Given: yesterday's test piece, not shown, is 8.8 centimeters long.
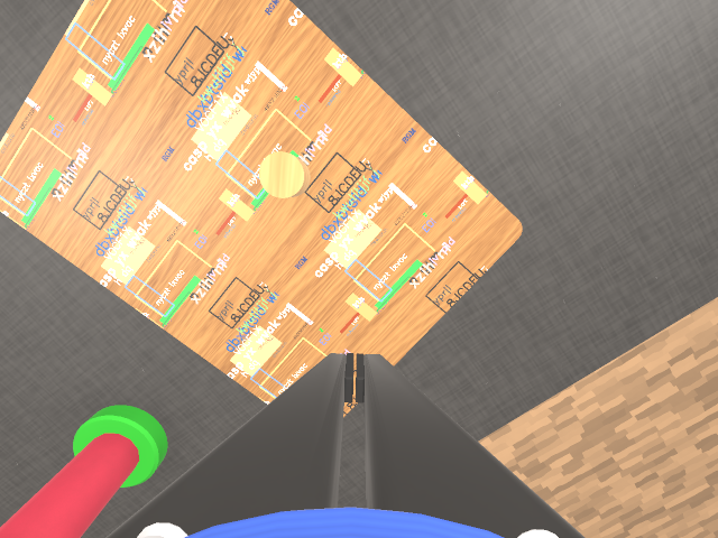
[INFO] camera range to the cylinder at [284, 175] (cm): 28
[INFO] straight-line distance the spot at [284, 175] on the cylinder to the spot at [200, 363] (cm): 22
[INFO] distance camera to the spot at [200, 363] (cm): 36
